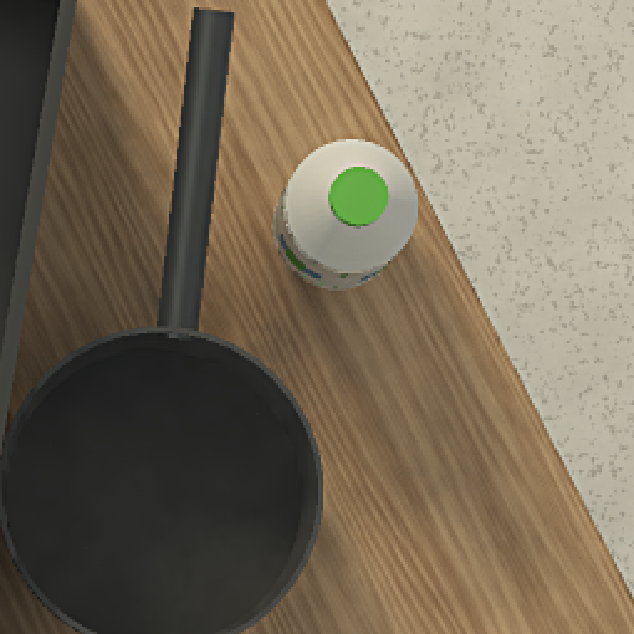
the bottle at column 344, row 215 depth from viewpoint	2.9 meters
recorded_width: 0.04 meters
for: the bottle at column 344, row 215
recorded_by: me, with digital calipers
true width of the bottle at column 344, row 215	0.04 meters
